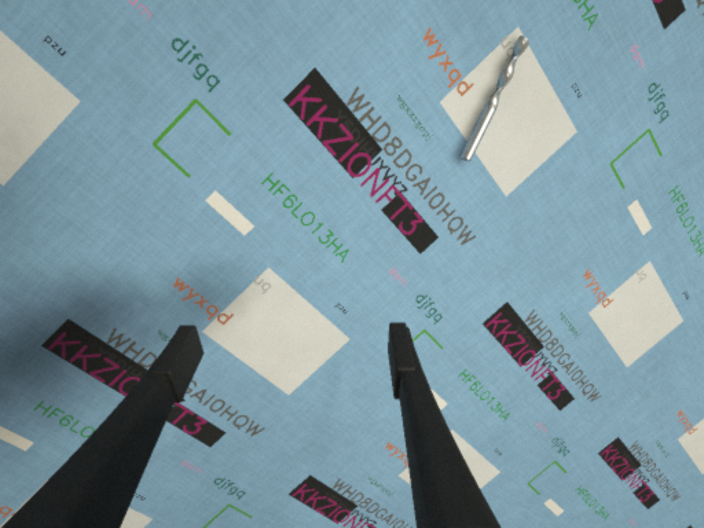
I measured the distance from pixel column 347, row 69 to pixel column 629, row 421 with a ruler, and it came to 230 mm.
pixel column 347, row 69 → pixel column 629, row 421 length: 230 mm
